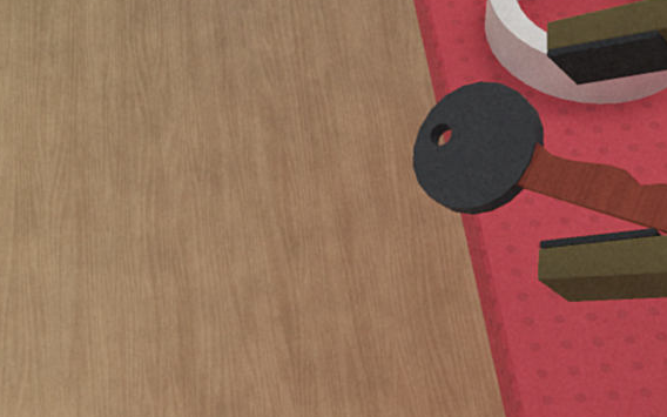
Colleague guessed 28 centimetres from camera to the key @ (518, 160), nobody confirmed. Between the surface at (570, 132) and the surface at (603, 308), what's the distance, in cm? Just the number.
9.9
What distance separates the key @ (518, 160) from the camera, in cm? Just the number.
27.2
